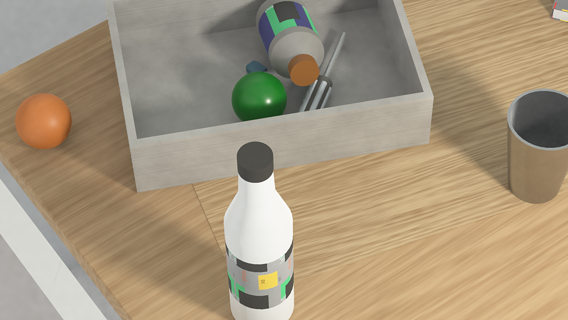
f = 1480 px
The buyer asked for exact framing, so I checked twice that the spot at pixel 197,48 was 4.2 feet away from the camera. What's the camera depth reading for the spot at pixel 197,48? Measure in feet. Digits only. 4.2
